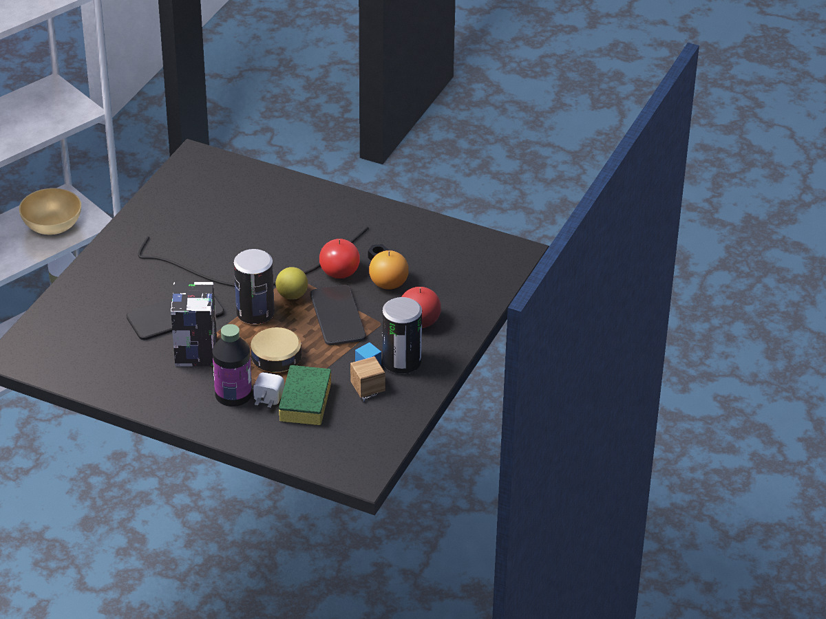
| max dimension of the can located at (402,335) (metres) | 0.13 |
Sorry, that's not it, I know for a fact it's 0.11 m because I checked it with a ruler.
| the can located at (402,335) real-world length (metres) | 0.11 |
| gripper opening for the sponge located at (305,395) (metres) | 0.06 |
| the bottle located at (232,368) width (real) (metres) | 0.05 |
